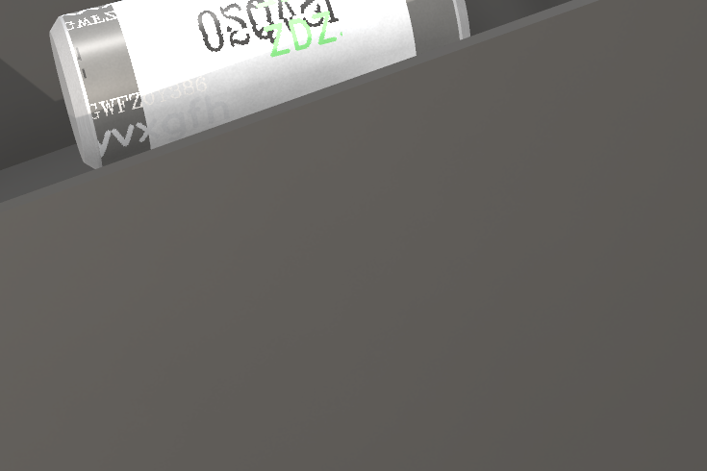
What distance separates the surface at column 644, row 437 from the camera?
49.6 cm

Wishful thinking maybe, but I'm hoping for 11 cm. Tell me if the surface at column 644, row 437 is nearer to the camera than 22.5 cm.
No

